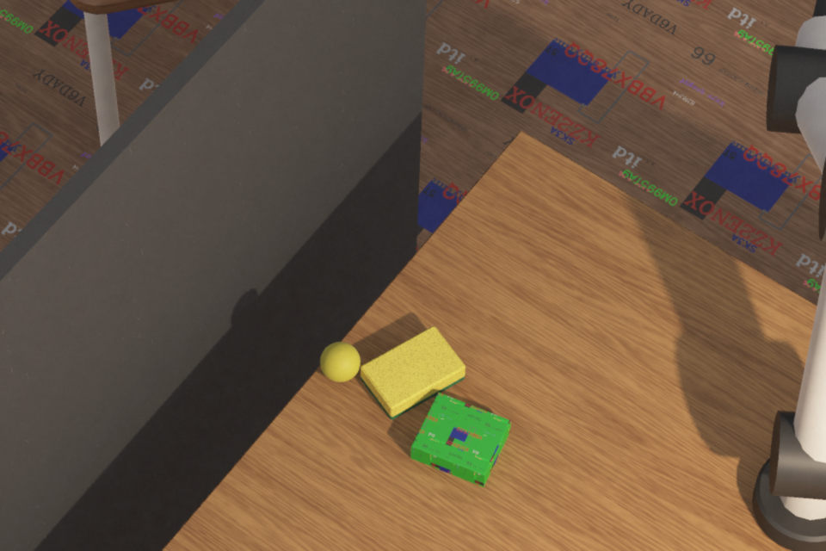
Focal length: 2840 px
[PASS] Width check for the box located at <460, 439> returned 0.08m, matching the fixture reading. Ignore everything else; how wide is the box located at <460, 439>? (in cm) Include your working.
True size: about 8.0 cm (as stated)
Answer: 8.0 cm
